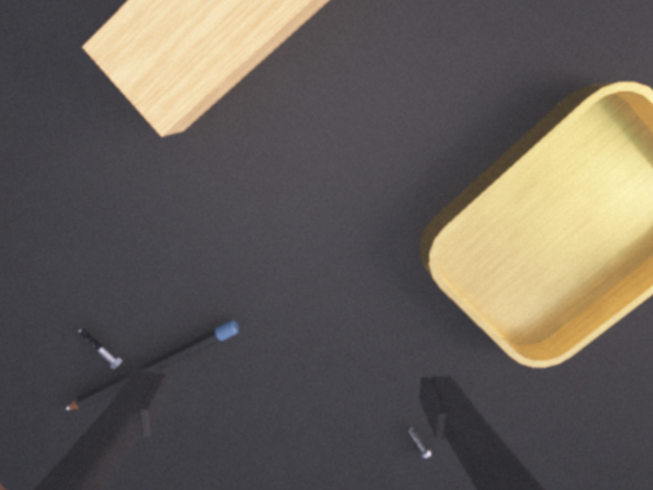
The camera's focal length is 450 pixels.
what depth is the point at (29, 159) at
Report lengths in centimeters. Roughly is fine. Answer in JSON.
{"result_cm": 26}
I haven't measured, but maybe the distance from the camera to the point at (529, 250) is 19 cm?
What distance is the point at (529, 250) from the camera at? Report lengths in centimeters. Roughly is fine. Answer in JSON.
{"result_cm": 30}
